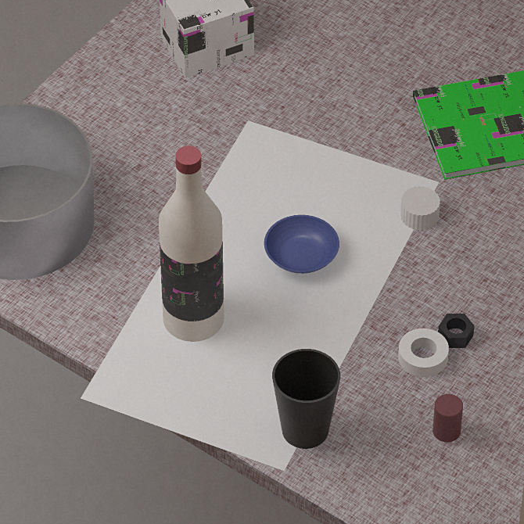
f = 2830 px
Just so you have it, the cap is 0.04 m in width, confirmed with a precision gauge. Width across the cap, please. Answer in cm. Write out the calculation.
True size = 4.0 cm (given)
So the width is 4.0 cm.
